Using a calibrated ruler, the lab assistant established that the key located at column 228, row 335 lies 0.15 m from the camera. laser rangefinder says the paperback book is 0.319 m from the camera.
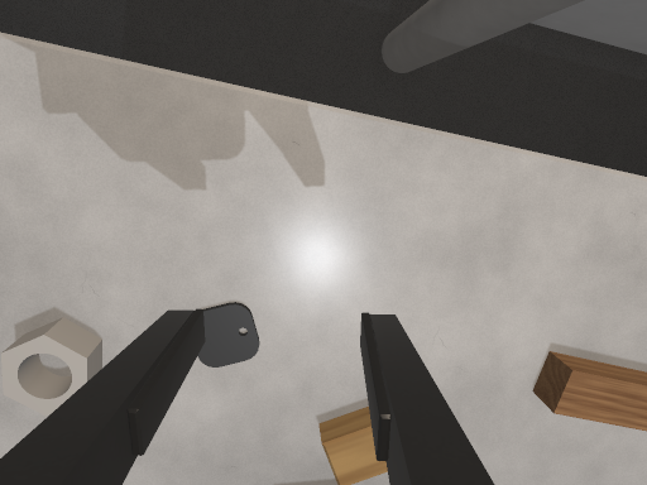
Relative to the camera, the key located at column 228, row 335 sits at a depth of 0.15 m.
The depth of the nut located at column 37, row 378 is 0.143 m.
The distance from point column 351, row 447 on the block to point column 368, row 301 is 0.051 m.
